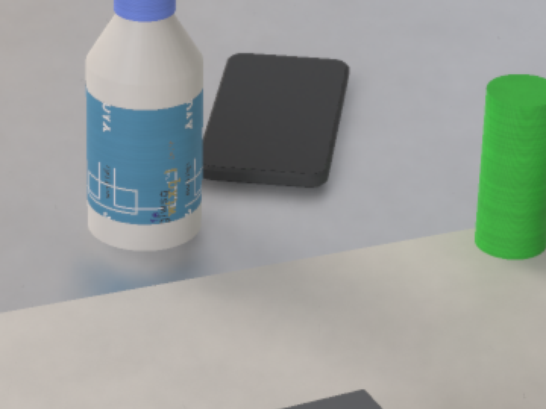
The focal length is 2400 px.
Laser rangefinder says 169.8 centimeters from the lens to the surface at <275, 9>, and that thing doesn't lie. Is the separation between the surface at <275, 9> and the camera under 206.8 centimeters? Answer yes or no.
yes
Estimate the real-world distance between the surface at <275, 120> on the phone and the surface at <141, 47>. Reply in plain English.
19.9 centimeters
